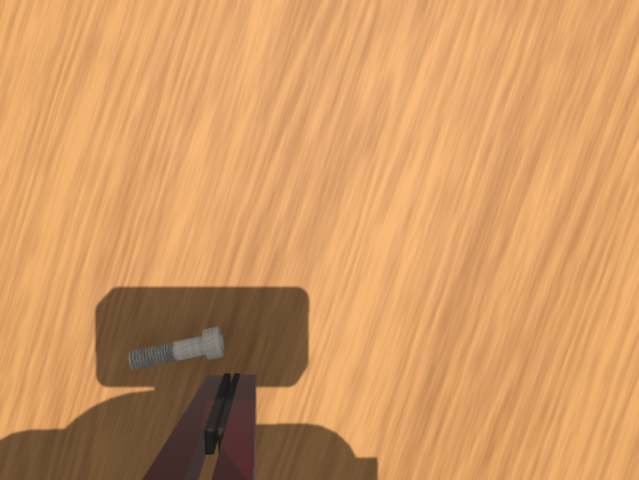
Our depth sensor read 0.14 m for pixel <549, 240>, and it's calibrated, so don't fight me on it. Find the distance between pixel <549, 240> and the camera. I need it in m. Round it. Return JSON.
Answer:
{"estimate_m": 0.14}
